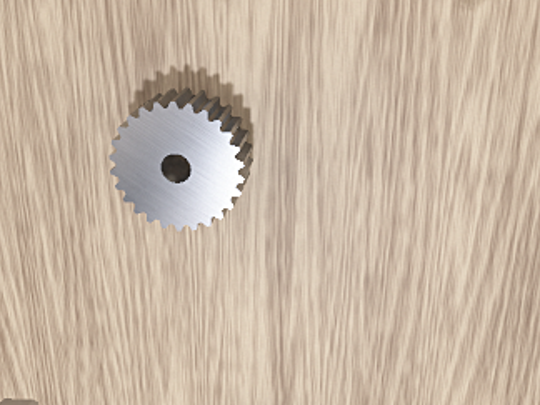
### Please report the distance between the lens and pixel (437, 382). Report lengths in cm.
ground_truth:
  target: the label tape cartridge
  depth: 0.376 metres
About 25.7 cm

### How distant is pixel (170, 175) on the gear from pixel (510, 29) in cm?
About 11.7 cm

